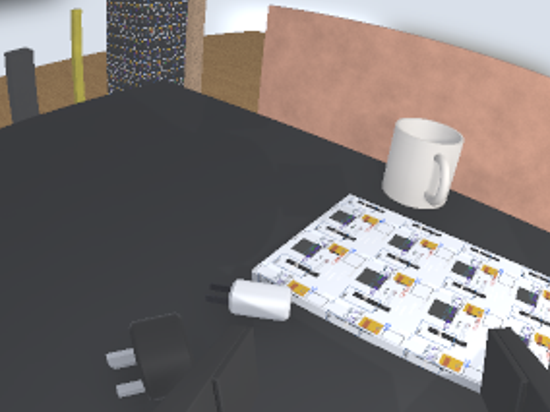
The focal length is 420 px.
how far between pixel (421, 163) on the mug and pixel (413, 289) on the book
approximately 15.8 centimeters
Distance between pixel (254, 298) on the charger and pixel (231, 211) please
approximately 14.4 centimeters
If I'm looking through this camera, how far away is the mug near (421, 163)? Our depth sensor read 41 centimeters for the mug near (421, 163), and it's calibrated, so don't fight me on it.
41 centimeters
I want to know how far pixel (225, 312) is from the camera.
approximately 29.6 centimeters
